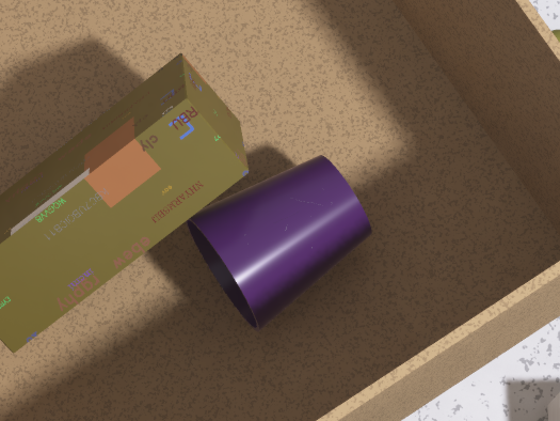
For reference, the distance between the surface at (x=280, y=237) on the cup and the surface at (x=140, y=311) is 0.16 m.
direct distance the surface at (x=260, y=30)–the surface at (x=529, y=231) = 0.29 m
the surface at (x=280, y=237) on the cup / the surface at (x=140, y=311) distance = 0.16 m
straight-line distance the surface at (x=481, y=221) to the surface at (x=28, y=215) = 0.4 m
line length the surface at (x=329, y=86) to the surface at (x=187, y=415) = 0.31 m
